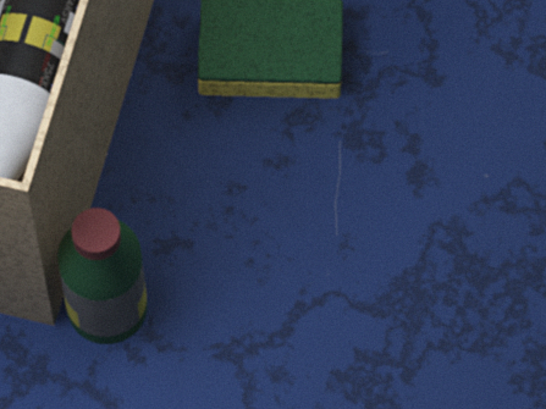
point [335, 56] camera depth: 2.02 m
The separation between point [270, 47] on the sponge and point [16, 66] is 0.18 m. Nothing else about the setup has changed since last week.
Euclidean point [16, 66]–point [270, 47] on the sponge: 0.18 m
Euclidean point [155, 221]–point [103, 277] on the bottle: 0.14 m
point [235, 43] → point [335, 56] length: 0.07 m
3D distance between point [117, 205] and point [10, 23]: 0.15 m
